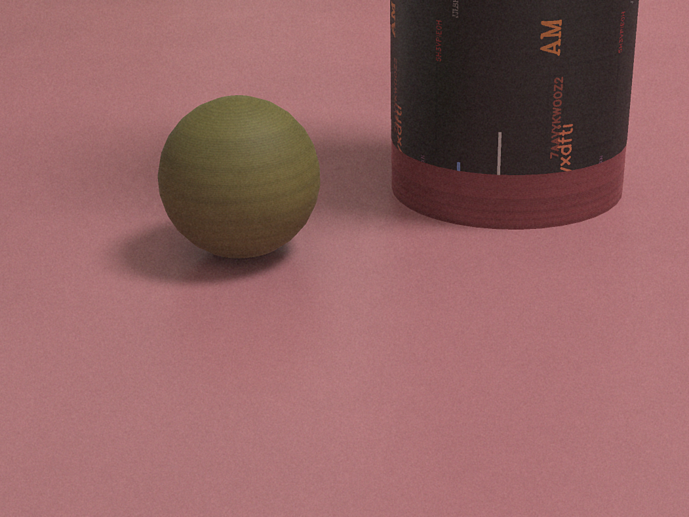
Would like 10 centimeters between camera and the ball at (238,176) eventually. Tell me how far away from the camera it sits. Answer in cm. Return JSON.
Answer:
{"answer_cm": 25.4}
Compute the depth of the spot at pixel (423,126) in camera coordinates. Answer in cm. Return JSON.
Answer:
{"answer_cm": 29}
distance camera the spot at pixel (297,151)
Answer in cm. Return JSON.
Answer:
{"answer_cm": 26.1}
